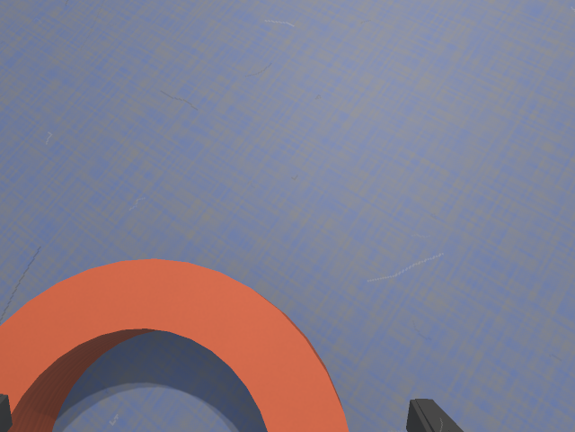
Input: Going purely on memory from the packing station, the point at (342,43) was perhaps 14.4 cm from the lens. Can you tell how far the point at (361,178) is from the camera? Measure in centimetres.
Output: 14.4 cm
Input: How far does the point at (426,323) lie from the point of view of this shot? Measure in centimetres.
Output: 12.8 cm
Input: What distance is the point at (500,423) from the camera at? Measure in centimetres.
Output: 11.9 cm
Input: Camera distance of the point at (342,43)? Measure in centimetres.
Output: 16 cm
